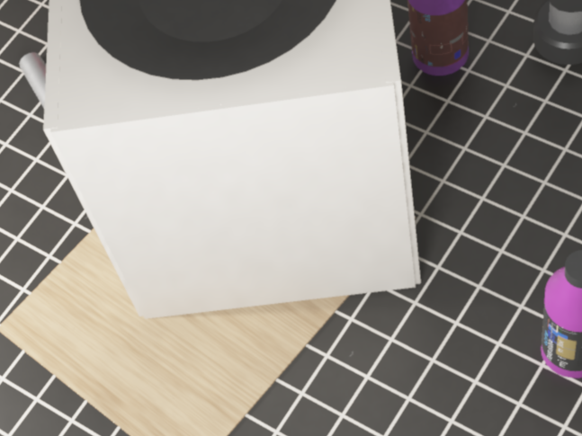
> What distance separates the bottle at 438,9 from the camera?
Depth: 132.3 cm.
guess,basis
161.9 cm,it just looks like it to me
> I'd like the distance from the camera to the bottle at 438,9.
It's roughly 132.3 cm from the lens.
